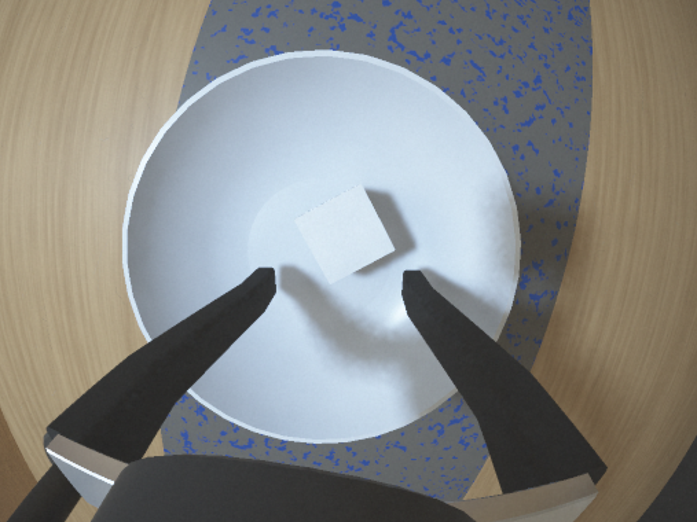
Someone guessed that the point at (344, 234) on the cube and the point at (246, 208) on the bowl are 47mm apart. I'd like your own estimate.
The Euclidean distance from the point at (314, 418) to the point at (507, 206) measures 144mm.
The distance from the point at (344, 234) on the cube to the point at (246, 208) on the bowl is 61mm.
